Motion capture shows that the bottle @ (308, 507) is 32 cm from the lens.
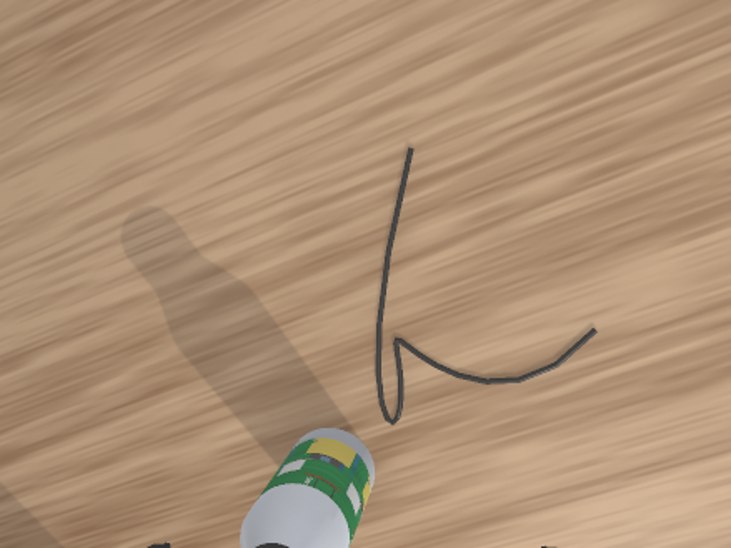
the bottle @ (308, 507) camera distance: 32 cm
